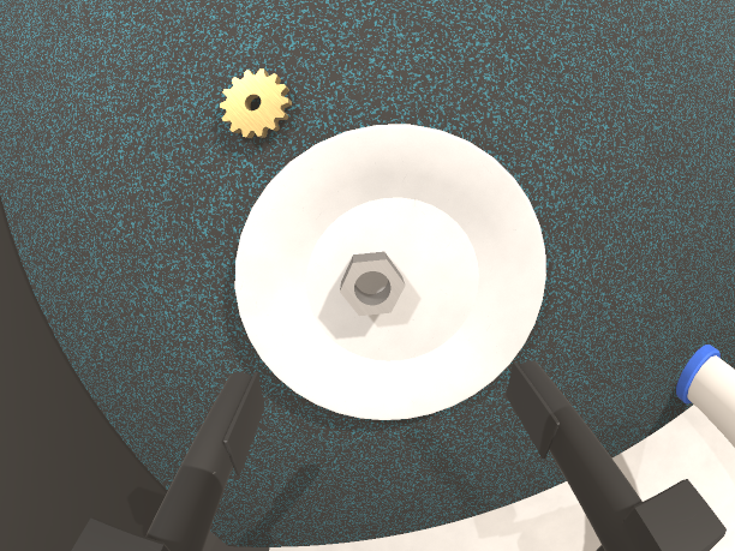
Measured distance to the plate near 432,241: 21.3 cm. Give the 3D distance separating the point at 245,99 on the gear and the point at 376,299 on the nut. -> About 15 cm.
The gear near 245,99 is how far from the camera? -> About 17.3 cm.
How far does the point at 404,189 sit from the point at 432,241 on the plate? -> About 3.9 cm.
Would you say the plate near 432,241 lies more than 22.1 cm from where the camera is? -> Nope.
